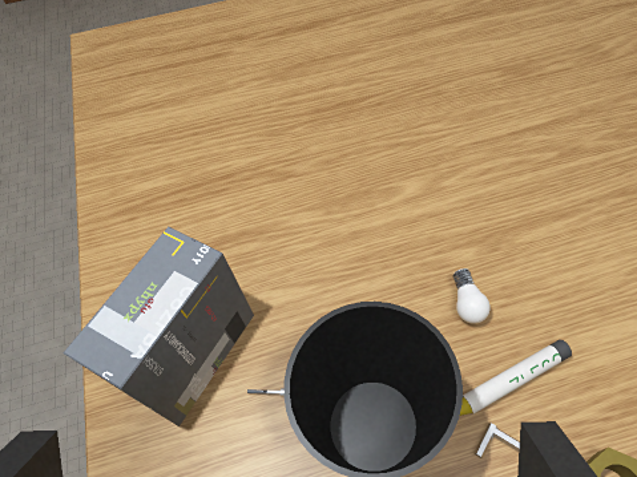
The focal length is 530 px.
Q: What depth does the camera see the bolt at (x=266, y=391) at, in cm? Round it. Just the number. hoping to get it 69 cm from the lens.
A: 38
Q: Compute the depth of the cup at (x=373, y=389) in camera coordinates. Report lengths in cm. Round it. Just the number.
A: 37
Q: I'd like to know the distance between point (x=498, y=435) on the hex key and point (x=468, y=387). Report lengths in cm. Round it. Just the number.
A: 4
